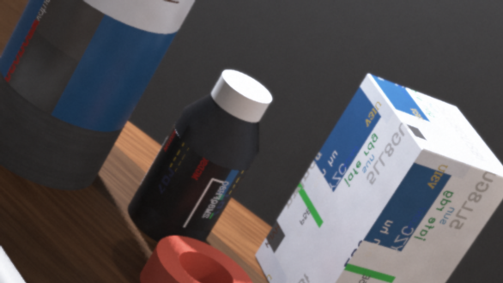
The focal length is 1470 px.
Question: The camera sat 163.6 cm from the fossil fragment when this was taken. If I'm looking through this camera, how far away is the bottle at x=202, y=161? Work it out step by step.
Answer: Physical span: about 4.6 cm
Endpoints: (166, 138), (240, 181)
Apparent span = sqrt((240 - 166)^2 + (181 - 138)^2) = 86 px
Depth = focal length * physical span / apparent span = 1470 * 4.6 / 86 = 78.6 cm
